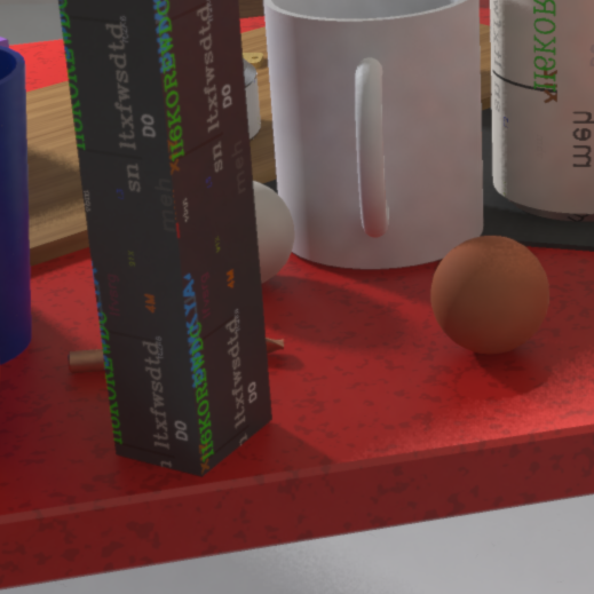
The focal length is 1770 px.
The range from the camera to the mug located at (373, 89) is 661 mm.
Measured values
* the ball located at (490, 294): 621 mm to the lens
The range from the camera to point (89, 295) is 719 mm.
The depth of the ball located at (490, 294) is 621 mm.
